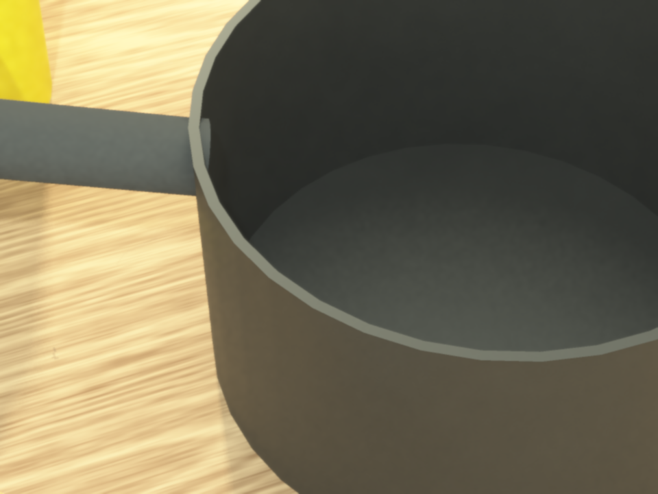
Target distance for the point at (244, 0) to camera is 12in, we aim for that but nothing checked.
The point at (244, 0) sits 25in from the camera.
